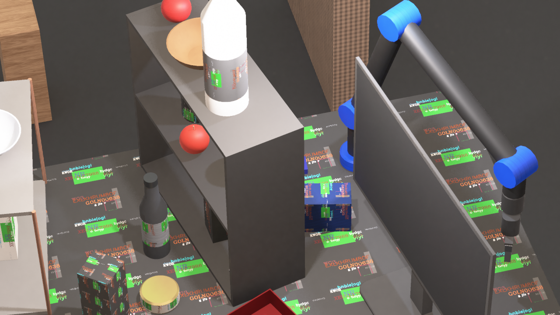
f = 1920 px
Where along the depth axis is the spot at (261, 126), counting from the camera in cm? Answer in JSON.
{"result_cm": 386}

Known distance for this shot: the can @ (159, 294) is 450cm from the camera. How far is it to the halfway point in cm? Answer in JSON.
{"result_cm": 225}

